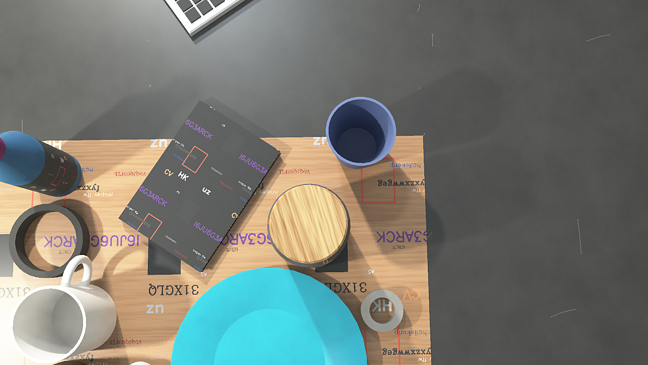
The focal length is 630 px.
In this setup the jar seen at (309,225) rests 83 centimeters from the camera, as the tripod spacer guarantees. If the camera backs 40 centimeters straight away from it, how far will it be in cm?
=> 123
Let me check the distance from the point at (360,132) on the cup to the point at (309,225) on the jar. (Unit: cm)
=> 26.4
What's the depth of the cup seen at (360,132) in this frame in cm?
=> 103.9
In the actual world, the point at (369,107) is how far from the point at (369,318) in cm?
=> 32.2
